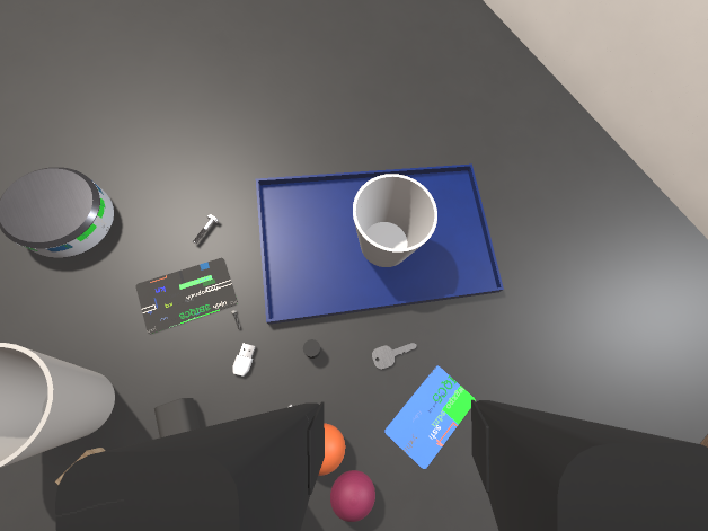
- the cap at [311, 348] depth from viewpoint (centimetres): 39
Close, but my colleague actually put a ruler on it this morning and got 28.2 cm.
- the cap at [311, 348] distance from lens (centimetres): 28.2
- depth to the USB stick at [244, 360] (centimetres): 28.7
